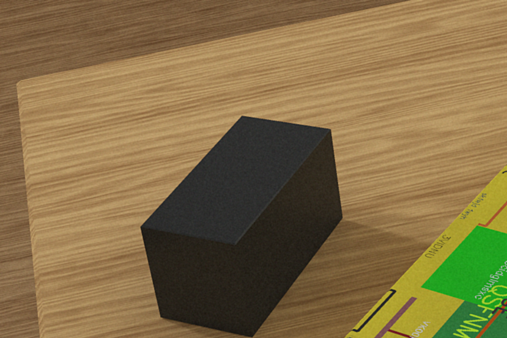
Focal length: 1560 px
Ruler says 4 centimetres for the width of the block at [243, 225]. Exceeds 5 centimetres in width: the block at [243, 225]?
no
